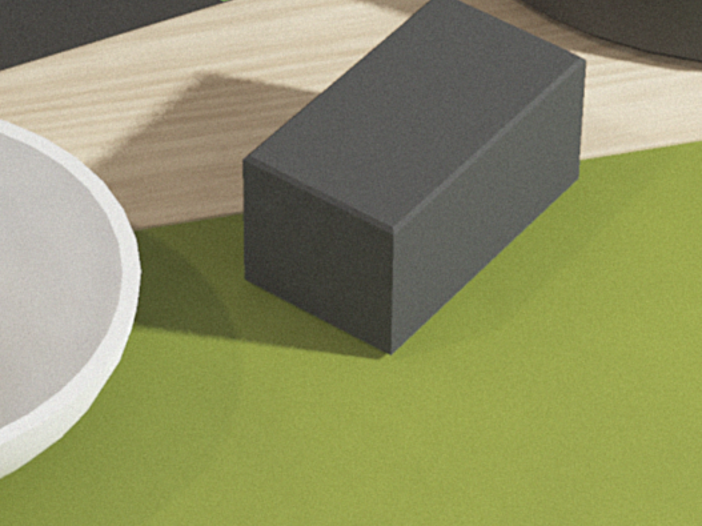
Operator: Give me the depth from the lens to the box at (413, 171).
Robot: 0.632 m
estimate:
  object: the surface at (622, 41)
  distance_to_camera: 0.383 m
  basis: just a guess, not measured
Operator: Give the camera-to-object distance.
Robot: 0.702 m
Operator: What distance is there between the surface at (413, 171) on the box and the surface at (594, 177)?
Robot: 0.059 m
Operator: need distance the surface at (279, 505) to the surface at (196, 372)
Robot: 0.036 m
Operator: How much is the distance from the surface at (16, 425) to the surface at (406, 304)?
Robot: 0.084 m
